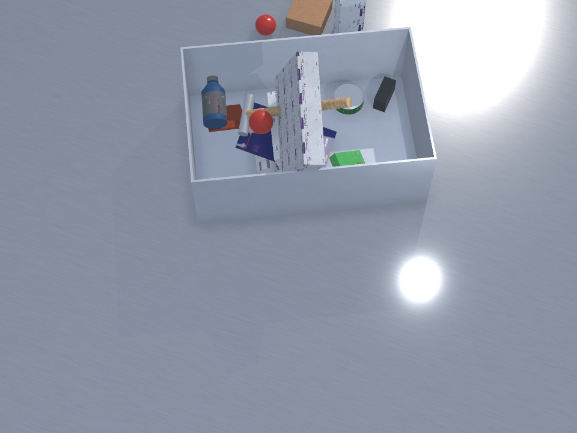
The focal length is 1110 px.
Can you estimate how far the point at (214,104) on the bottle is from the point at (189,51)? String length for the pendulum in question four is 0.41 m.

0.16 m

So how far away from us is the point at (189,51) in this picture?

2.86 m

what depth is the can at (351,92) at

3 m

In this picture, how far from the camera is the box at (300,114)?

2.64 m

